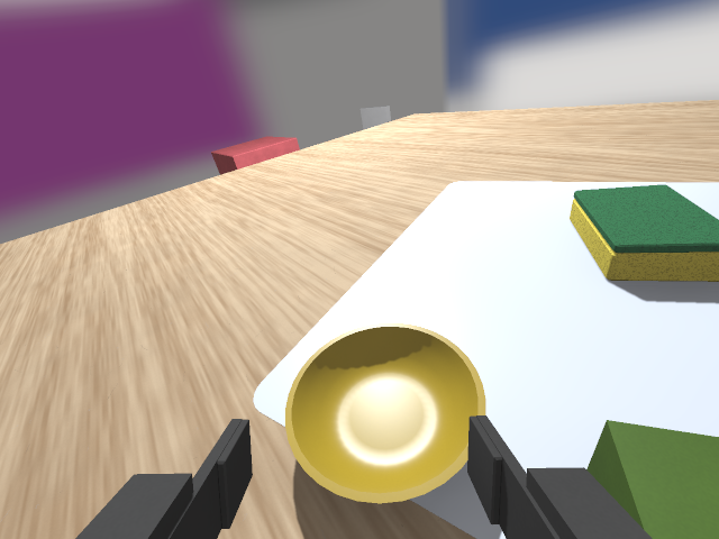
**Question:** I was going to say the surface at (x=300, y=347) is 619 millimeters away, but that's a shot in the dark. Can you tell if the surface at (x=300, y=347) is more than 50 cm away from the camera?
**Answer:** No

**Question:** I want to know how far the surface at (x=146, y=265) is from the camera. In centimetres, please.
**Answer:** The surface at (x=146, y=265) is at a depth of 36.5 cm.

